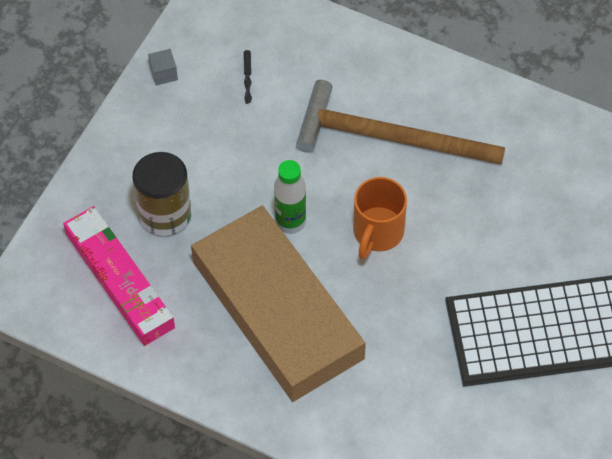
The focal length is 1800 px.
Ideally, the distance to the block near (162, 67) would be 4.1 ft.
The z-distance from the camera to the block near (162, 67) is 8.5 ft.
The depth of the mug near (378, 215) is 8.2 ft.
